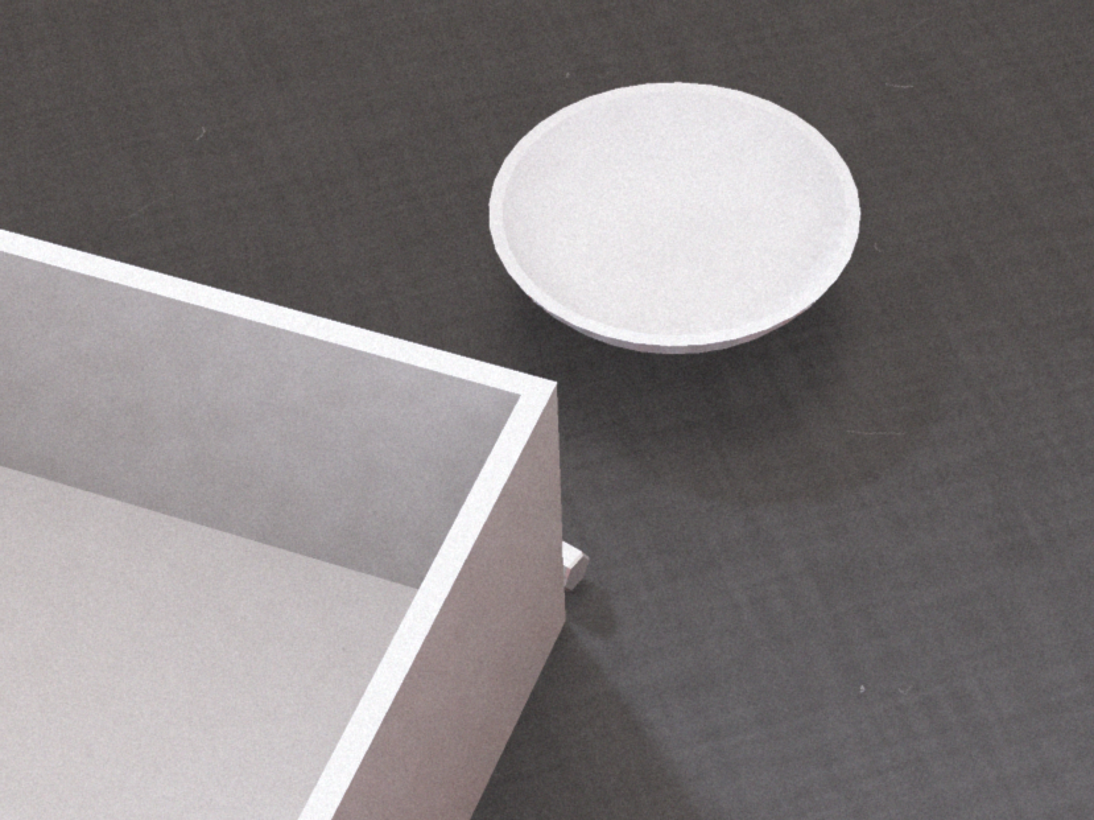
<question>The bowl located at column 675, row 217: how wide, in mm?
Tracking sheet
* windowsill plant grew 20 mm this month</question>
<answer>It's about 84 mm across.</answer>
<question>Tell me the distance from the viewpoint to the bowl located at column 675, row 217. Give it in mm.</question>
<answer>Around 671 mm.</answer>
